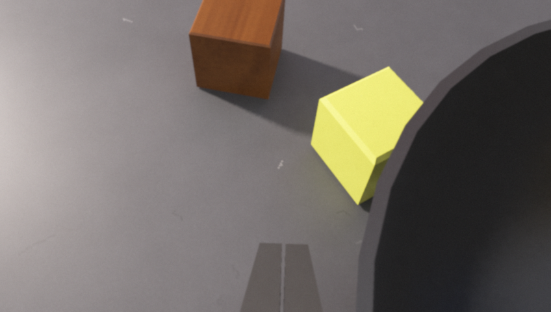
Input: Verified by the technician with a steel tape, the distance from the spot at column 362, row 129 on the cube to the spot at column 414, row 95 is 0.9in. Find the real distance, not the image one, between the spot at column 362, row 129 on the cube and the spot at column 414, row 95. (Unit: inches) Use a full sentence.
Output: The vector from the spot at column 362, row 129 on the cube to the spot at column 414, row 95 has a length of 0.9in.
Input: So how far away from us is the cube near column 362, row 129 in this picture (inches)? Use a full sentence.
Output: Seen from the camera, the cube near column 362, row 129 lies at a depth of 5.6in.
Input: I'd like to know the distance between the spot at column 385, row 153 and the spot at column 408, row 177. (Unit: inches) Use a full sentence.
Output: Measured in 3D, the distance from the spot at column 385, row 153 to the spot at column 408, row 177 is 1.3in.
